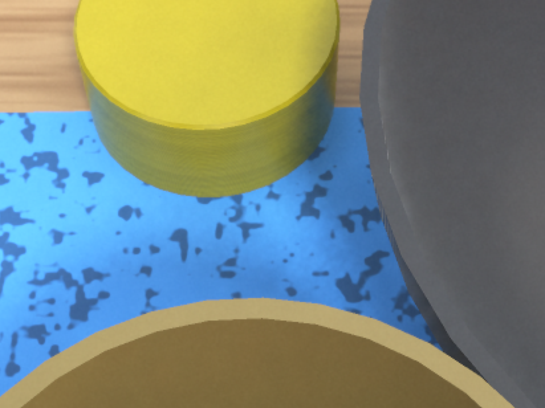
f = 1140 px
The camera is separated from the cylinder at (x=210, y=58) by 24 cm.
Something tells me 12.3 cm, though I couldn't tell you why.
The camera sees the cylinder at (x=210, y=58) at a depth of 24 cm.
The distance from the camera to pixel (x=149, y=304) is 24.2 cm.
